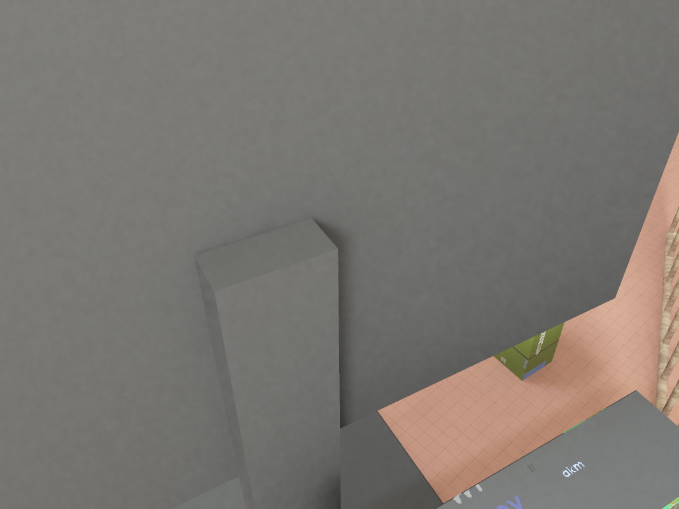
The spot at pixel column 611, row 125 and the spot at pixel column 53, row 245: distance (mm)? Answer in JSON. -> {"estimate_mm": 299}
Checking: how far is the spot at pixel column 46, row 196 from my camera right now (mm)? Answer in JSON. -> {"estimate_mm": 217}
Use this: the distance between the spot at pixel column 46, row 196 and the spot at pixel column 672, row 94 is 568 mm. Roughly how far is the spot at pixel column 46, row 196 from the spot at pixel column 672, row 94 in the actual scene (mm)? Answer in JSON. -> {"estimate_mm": 568}
